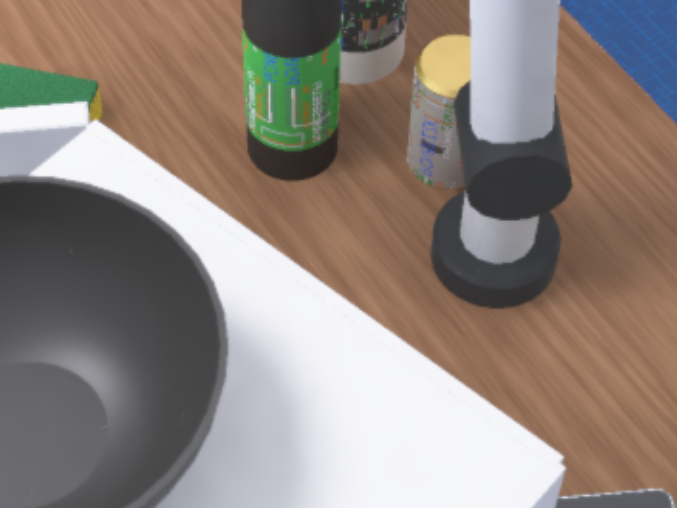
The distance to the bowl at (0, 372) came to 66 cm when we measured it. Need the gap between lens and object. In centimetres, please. 66 cm.
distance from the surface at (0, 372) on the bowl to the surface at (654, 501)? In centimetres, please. About 65.1 cm.
